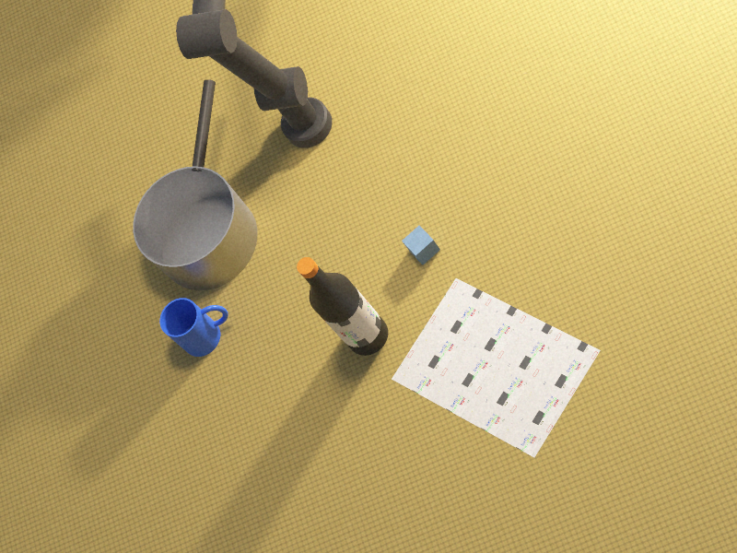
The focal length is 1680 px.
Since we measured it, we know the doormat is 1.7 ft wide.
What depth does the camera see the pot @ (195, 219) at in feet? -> About 10.3 ft
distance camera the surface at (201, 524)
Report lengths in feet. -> About 9.5 ft
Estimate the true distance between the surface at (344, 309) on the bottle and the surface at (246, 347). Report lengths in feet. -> About 1 ft
